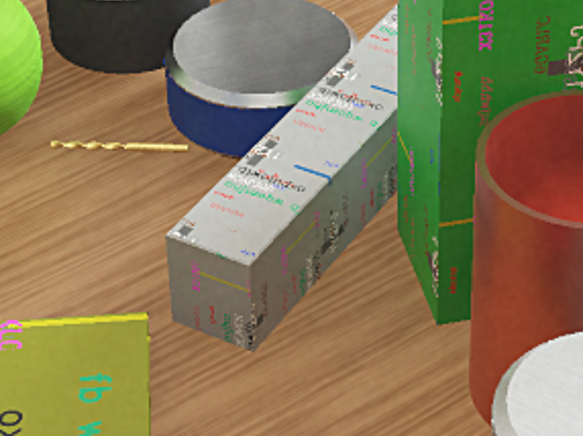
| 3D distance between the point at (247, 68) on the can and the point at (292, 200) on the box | 10.6 cm |
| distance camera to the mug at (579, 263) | 67.6 cm |
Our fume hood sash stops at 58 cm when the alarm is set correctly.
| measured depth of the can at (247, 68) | 86.8 cm |
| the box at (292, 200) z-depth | 78.1 cm |
